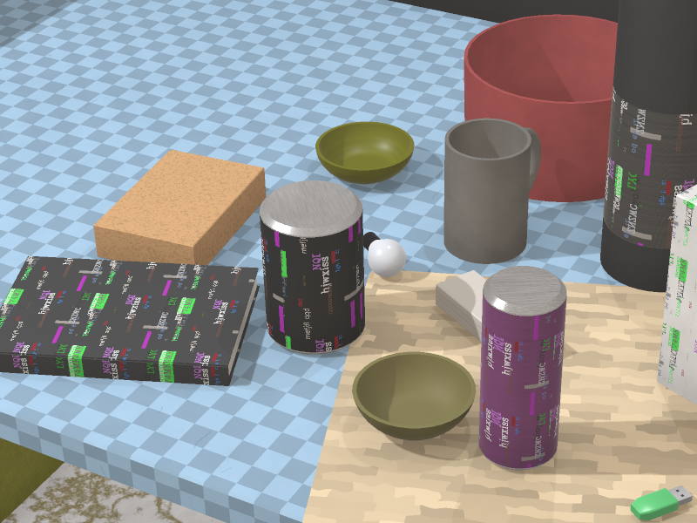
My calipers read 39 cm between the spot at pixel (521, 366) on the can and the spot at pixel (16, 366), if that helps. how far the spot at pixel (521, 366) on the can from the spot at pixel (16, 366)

Straight line: 39 cm.

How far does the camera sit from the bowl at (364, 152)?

The depth is 145 cm.

